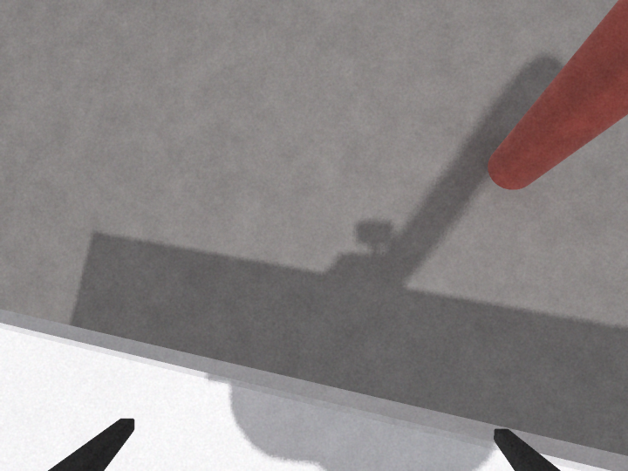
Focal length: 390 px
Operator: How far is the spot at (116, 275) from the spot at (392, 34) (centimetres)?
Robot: 78.8 cm
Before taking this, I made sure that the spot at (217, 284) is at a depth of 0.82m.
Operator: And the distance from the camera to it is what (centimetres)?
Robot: 82 cm
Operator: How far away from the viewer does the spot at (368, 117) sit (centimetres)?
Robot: 81.6 cm
